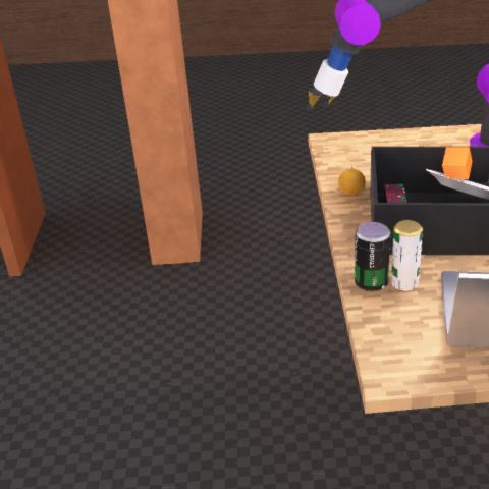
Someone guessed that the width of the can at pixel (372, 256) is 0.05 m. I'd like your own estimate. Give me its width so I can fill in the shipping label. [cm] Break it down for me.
Distance from the camera ≈ 140.3 cm
Endpoints: (355, 256), (388, 256)
Apparent span = 388 - 355 = 33 px
Focal length ≈ 750 px
Actual span = distance from the camera * apparent span / focal length = 140.3 * 33 / 750 = 6.2 cm
